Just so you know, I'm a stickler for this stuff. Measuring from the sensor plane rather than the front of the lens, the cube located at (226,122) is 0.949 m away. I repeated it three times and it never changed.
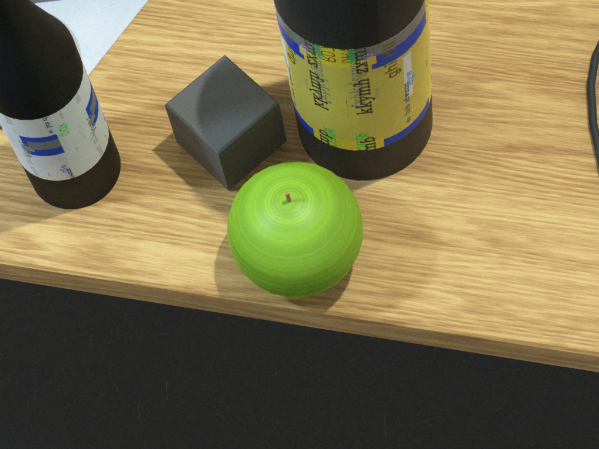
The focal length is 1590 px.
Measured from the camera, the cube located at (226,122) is 0.949 m away.
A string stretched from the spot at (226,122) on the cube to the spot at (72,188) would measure 0.103 m.
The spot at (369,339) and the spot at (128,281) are 0.738 m apart.
